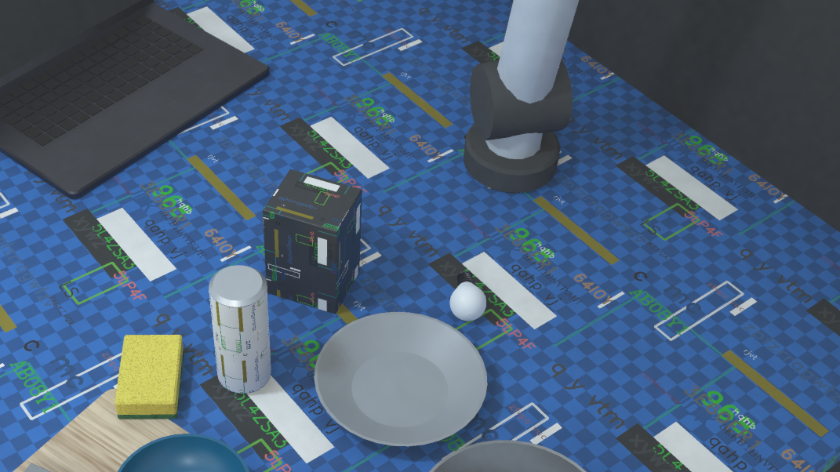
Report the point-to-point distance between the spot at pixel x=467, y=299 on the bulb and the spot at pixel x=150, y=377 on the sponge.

About 13 in

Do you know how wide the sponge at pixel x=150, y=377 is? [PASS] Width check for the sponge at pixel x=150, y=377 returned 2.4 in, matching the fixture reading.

2.4 in

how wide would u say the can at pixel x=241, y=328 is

About 2 in

